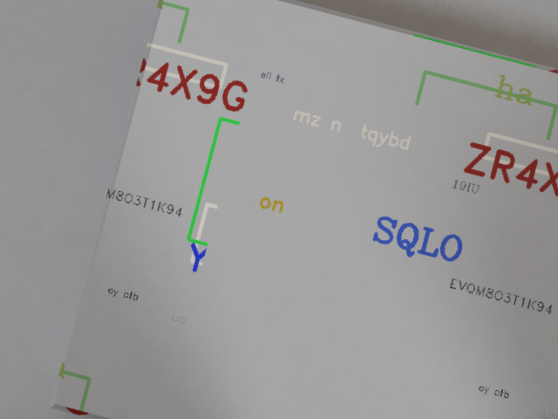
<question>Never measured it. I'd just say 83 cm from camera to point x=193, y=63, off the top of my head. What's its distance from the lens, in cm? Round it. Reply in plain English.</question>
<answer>Somewhere near 43 cm.</answer>
